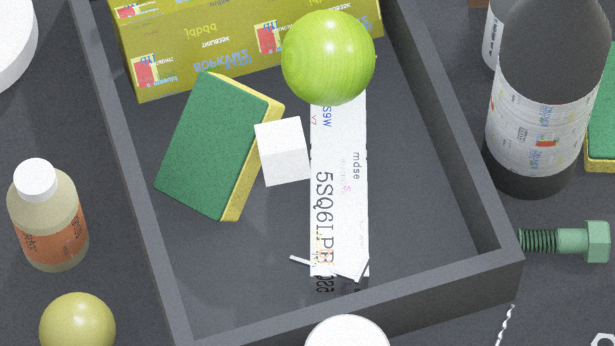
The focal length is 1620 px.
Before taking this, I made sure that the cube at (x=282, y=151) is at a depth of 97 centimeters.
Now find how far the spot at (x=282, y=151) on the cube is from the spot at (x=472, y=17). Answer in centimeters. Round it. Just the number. 21
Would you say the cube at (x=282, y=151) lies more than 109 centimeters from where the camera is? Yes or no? No.
